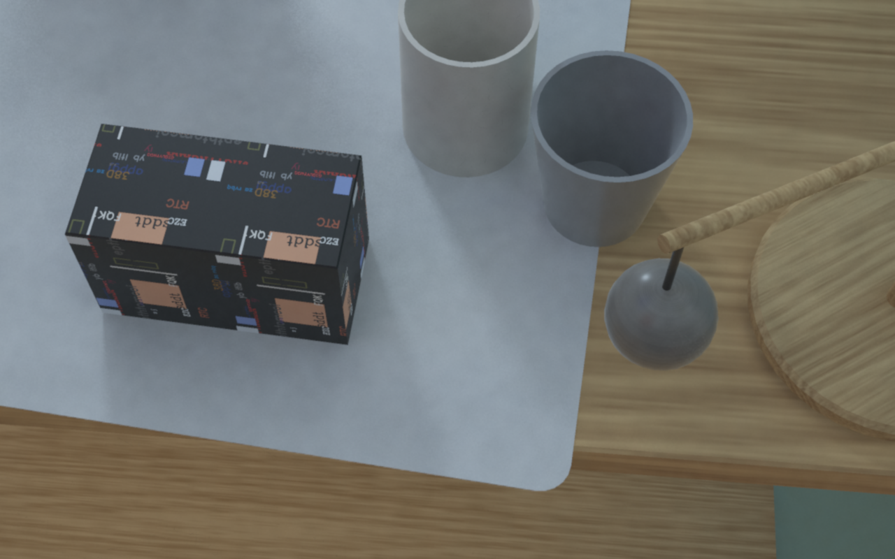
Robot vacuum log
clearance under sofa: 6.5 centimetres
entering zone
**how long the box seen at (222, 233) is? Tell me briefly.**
The true length of the box seen at (222, 233), not its pixel size, is 14.7 centimetres.

